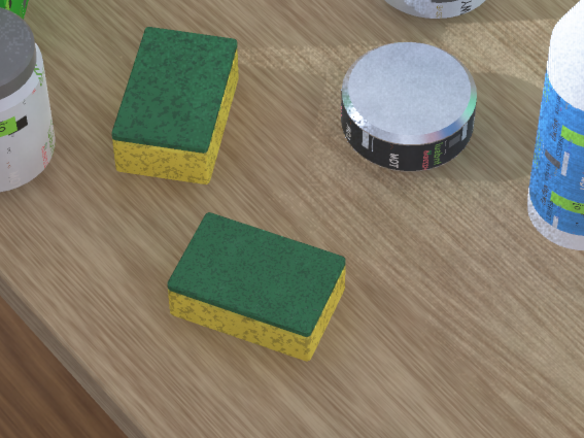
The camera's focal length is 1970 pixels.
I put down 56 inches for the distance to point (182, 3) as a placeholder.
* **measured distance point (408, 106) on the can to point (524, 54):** 4.6 inches.
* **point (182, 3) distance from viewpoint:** 51.9 inches.
